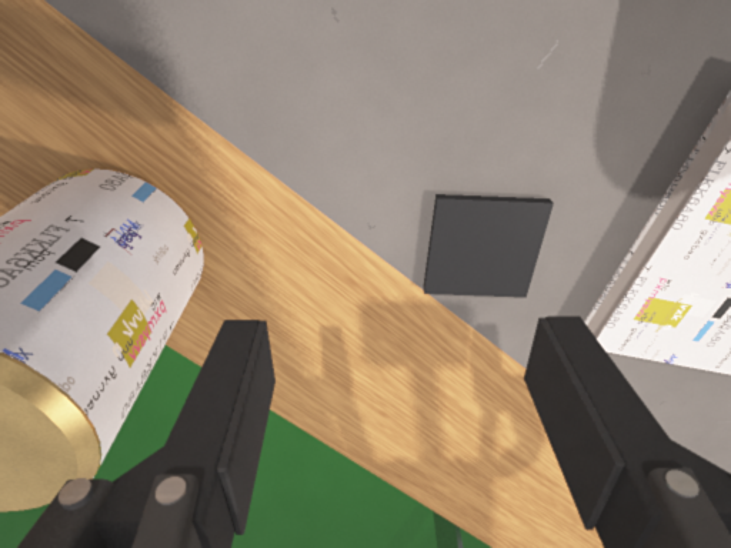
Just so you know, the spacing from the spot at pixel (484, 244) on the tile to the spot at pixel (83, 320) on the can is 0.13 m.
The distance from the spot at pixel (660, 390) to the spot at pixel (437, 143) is 0.167 m.
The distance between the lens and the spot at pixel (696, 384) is 0.22 m.
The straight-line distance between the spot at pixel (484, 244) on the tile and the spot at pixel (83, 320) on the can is 0.13 m.
